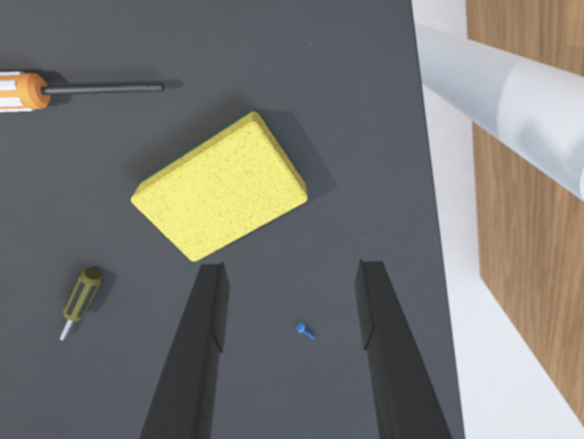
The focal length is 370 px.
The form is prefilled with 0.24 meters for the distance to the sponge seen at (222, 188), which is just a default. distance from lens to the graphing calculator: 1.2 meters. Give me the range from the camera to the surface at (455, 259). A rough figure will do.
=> I'd estimate 1.33 meters.
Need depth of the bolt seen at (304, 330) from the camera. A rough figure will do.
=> I'd say 0.41 meters.
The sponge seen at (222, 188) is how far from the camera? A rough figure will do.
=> 0.27 meters or so.
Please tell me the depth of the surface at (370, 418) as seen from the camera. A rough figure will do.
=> Estimated at 0.53 meters.
